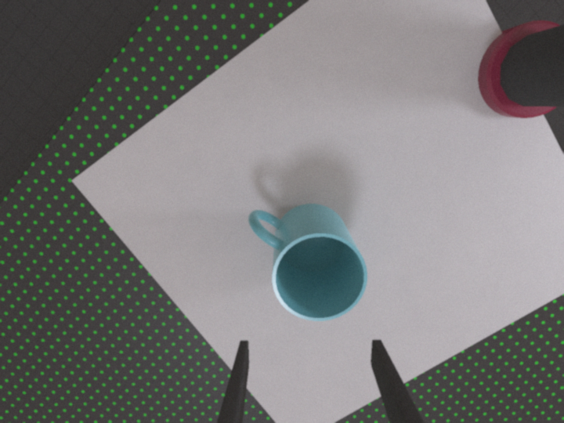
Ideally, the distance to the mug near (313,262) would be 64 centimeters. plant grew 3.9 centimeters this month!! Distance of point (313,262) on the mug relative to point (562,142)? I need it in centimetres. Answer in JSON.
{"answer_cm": 113.6}
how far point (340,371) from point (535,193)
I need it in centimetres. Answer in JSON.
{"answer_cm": 30.7}
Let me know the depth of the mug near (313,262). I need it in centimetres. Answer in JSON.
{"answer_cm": 44.3}
